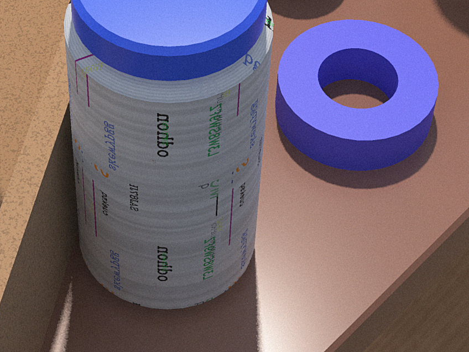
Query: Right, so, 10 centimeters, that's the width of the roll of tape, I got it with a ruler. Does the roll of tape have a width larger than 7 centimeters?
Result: yes
